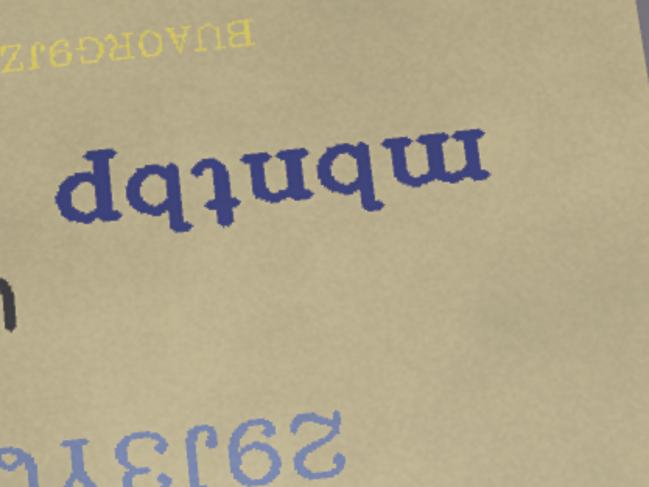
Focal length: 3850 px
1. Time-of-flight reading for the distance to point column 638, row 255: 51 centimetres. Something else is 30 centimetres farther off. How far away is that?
That would be 81 centimetres.
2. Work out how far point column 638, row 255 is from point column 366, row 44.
Straight line: 4.9 centimetres.
